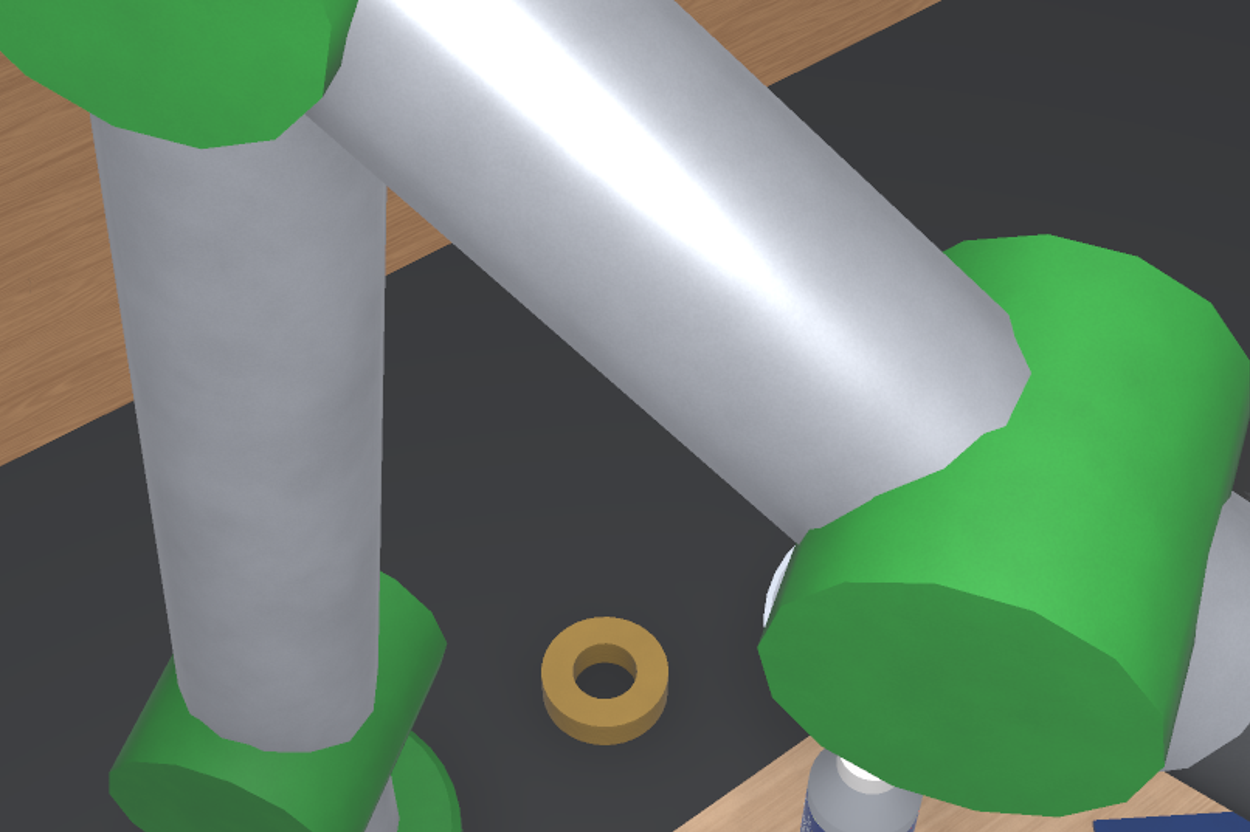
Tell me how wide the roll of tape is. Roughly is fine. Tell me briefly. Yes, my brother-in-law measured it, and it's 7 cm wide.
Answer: 7 cm
